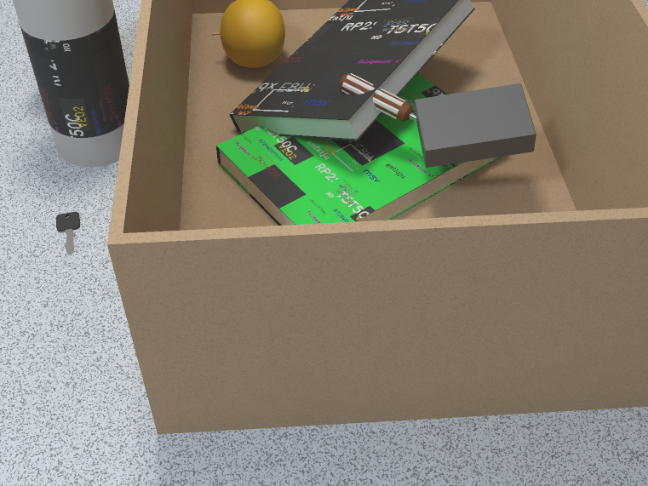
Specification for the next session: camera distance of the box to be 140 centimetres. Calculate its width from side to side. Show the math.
Depth: about 75.3 cm
Edge pixels: (470, 91), (481, 159)
Apparent size = sqrt((481 - 470)^2 + (159 - 91)^2) = 69 px
Focal length: about 820 px
Actual size = depth * apparent size / focal length = 75.3 * 69 / 820 = 6.3 cm
